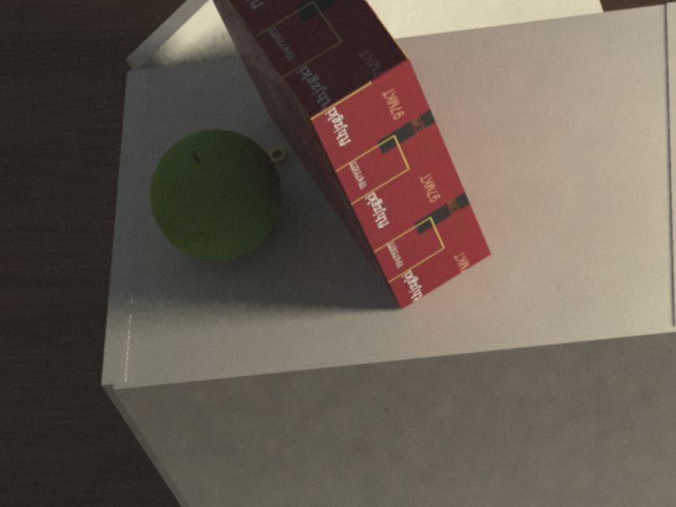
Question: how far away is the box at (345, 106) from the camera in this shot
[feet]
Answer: 5.6

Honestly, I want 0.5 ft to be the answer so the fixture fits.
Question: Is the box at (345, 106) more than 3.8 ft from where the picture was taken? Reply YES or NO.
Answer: YES

